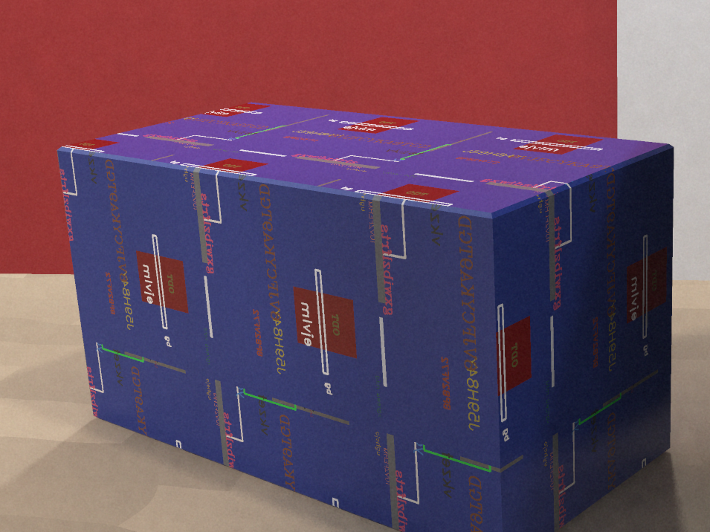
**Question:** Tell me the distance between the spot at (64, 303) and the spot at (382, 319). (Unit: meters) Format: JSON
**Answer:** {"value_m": 0.202}

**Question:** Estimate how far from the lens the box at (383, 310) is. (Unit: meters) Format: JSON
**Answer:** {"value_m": 0.247}

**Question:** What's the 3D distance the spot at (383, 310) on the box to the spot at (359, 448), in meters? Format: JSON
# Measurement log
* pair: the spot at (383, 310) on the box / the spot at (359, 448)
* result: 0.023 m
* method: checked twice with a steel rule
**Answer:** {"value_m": 0.023}

